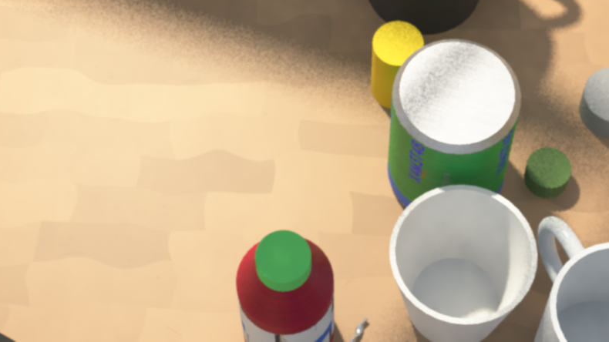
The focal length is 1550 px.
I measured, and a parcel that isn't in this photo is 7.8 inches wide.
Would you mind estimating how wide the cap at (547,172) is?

roughly 1.1 inches

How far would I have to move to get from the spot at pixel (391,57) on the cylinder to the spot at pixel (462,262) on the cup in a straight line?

roughly 5.2 inches

